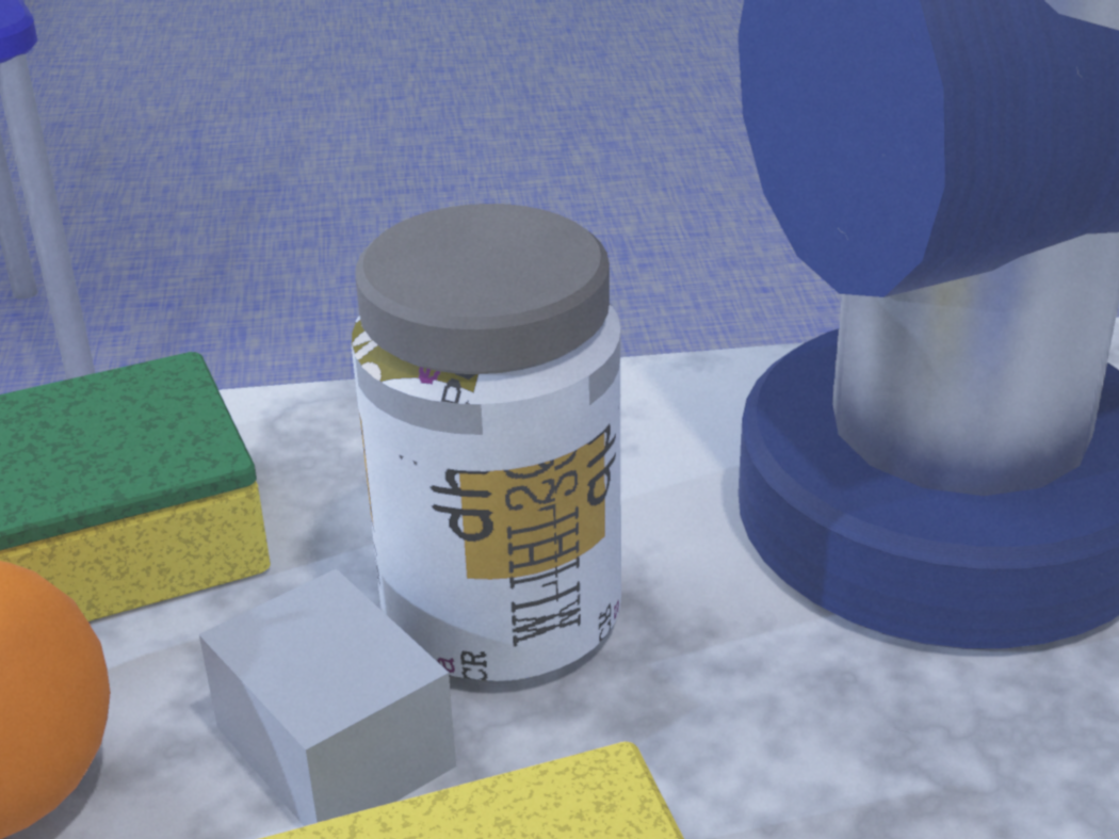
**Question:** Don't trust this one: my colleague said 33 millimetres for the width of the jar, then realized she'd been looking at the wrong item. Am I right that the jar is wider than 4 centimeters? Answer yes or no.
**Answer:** Yes

